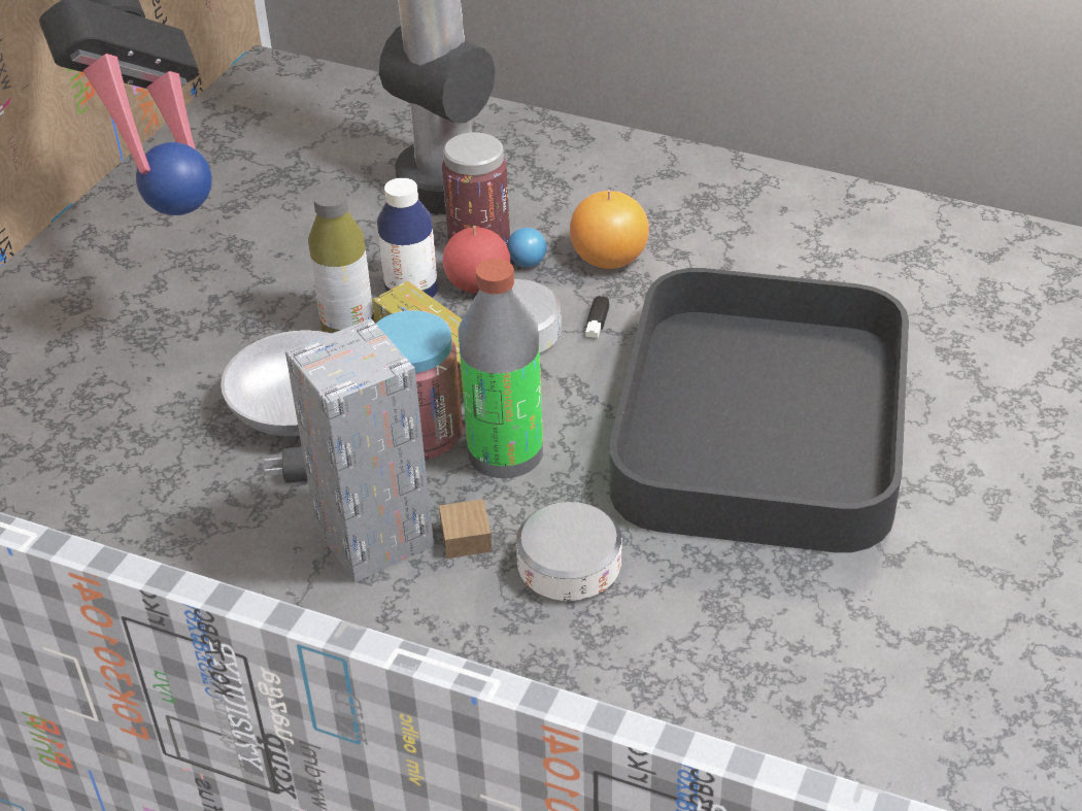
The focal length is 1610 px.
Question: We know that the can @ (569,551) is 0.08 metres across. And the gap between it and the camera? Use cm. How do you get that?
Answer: Real size = 8.0 cm (from the question)
Edges: (516, 551), (620, 551)
Size in the image = 620 - 516 = 104 px
Depth = focal length · real size / size in the image = 1610 · 8.0 / 104 = 123.8 cm
